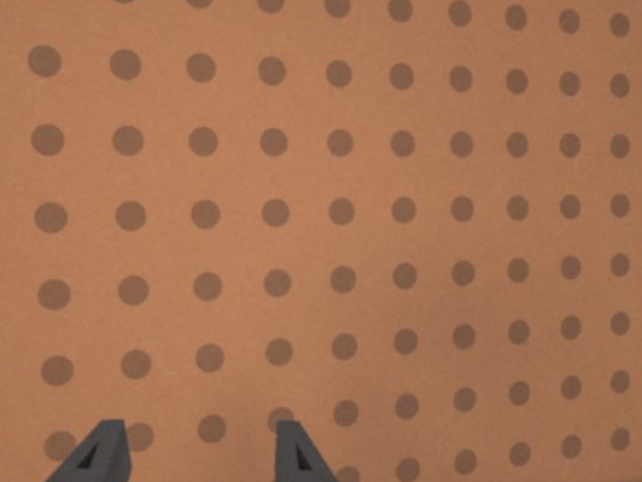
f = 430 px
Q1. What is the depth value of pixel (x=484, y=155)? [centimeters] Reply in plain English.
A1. The camera is separated from pixel (x=484, y=155) by 21 cm.

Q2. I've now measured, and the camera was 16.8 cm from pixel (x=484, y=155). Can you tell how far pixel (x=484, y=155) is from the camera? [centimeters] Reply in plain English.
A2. The distance between the lens and pixel (x=484, y=155) is 16.8 cm.

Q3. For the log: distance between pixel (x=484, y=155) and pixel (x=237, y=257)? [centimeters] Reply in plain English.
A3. Straight-line distance, pixel (x=484, y=155) to pixel (x=237, y=257): 9.7 cm.

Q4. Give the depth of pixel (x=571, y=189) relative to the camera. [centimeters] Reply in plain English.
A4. The distance between the lens and pixel (x=571, y=189) is 18.2 cm.

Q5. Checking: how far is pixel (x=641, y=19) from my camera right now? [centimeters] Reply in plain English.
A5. Pixel (x=641, y=19) is at a depth of 19.1 cm.

